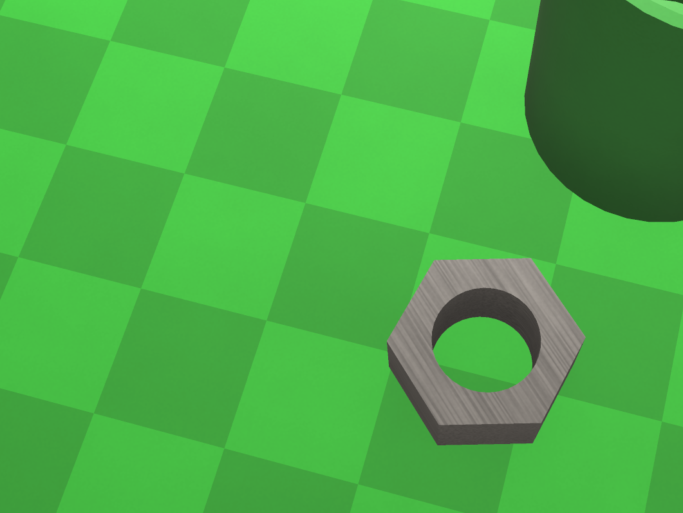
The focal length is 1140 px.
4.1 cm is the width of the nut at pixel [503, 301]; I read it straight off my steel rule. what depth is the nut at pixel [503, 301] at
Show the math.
True size ~ 4.1 cm (as stated)
Edge pixels: (387, 353), (579, 349)
Size in the image = sqrt((579 - 387)**2 + (353 - 349)**2) = 192 px
Distance from the camera = focal length * true size / size in the image = 1140 * 4.1 / 192 = 24.3 cm
